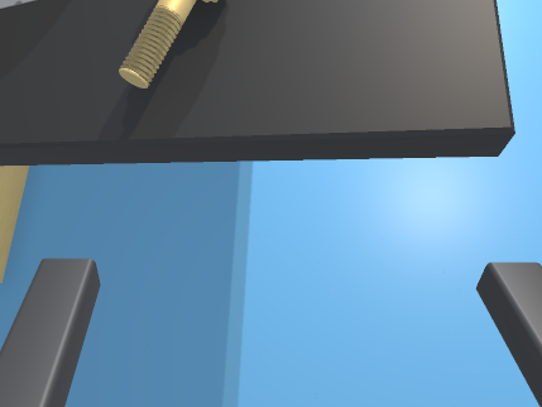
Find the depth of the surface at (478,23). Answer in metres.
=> 0.217 m
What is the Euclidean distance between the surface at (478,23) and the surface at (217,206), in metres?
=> 0.732 m
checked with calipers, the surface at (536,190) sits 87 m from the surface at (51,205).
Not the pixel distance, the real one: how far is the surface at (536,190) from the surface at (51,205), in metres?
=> It looks closer to 0.925 m, so I'd double-check that 87 m.
